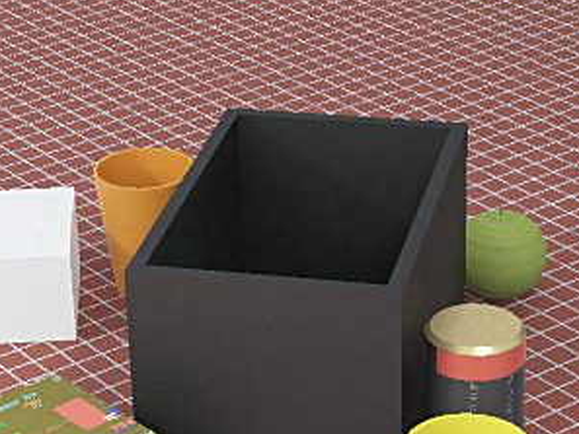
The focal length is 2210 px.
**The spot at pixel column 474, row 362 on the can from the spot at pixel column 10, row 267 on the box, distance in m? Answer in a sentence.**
Measured in 3D, the distance from the spot at pixel column 474, row 362 on the can to the spot at pixel column 10, row 267 on the box is 0.42 meters.

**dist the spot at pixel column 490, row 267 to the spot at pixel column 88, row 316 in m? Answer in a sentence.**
The 3D distance between the spot at pixel column 490, row 267 and the spot at pixel column 88, row 316 comes to 0.34 meters.

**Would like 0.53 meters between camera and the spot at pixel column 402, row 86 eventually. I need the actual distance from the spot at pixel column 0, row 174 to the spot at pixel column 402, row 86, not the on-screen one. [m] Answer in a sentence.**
The 3D distance between the spot at pixel column 0, row 174 and the spot at pixel column 402, row 86 comes to 0.44 meters.

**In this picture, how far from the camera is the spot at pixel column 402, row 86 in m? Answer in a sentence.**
In camera coordinates, the spot at pixel column 402, row 86 has a depth of 2.3 meters.

